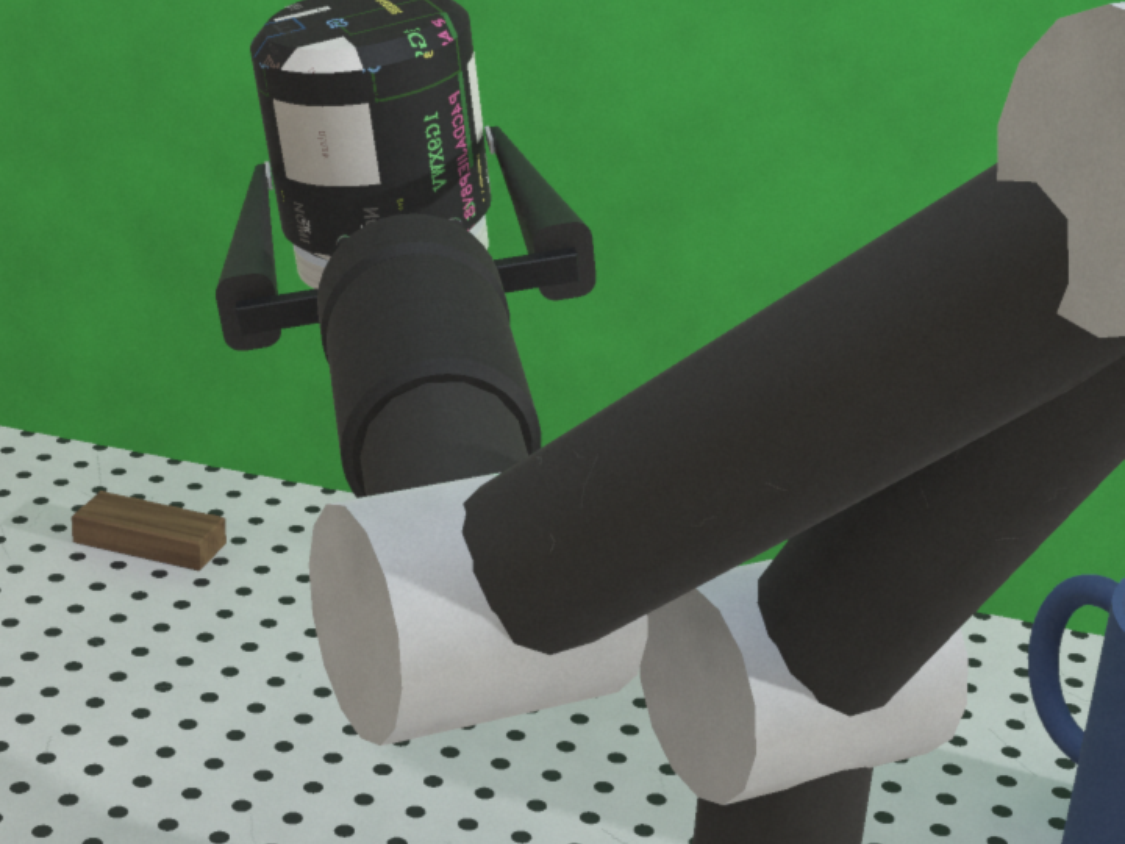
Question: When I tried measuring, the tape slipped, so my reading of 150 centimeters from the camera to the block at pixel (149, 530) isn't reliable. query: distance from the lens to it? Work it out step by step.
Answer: True span ~ 6.1 cm
Edge pixels: (76, 514), (222, 546)
Apparent span = sqrt((222 - 76)**2 + (546 - 514)**2) = 149 px
Focal length ~ 2050 px
Depth = focal length * true span / apparent span = 2050 * 6.1 / 149 = 83.9 cm
